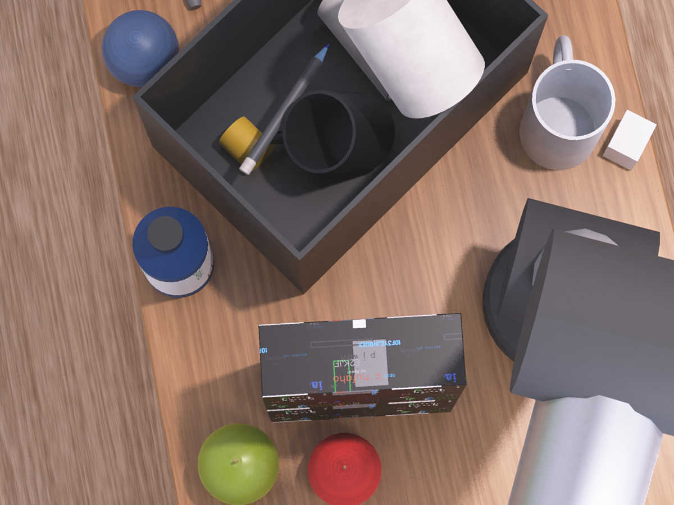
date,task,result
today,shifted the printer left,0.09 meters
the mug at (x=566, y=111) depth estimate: 1.68 meters.
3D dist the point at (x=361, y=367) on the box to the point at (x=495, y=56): 0.4 meters.
